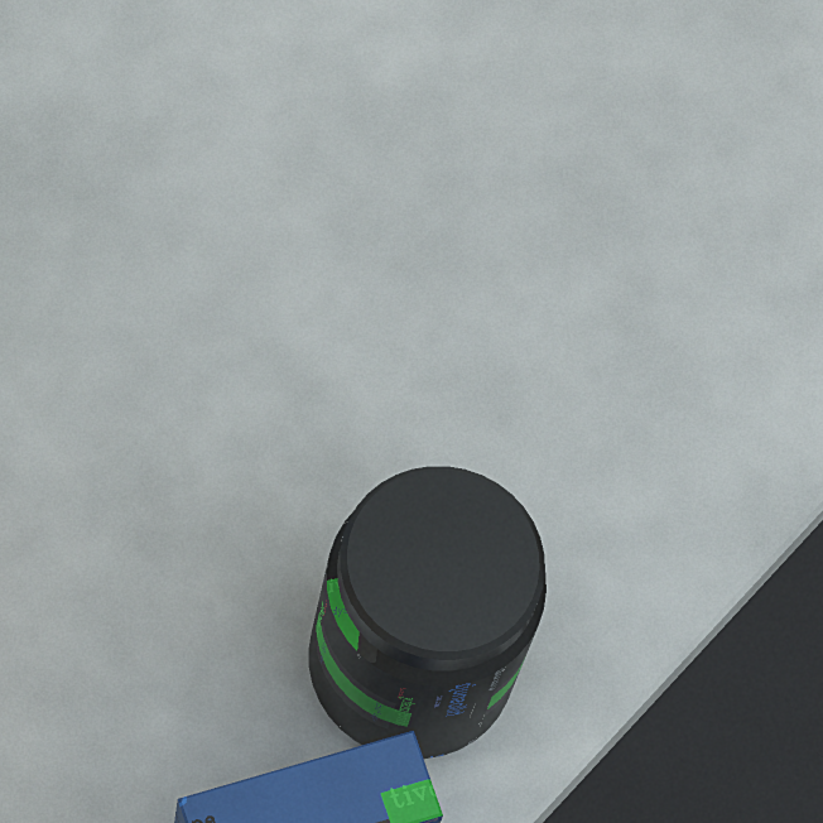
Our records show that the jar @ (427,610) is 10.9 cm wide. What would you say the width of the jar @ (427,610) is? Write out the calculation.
Real span = 10.9 cm (as stated)
Answer: 10.9 cm
